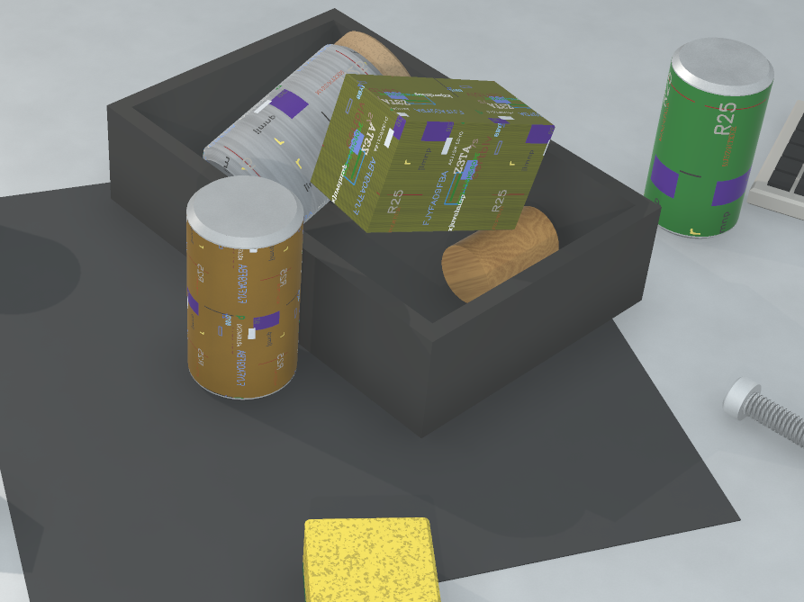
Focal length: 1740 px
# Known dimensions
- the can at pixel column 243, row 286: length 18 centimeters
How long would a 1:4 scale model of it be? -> That comes to 4.5 centimeters.
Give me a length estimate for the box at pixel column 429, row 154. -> It's 18.8 centimeters long.
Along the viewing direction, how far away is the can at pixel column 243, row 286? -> 131.8 centimeters from the camera.
